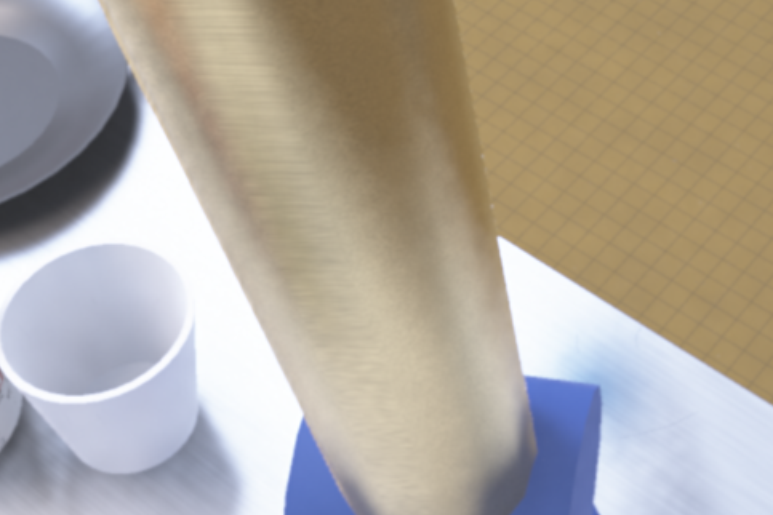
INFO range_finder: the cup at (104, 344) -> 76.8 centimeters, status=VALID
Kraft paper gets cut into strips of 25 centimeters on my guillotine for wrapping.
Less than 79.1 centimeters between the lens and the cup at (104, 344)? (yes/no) Yes
